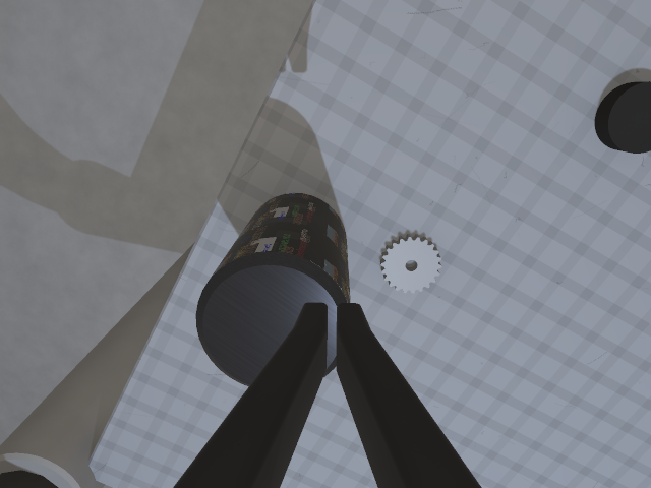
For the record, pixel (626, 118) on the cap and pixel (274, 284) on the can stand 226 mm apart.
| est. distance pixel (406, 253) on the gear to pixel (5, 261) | 1036 mm |
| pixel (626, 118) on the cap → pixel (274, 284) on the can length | 226 mm |
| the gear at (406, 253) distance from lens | 300 mm |
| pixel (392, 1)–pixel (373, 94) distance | 51 mm |
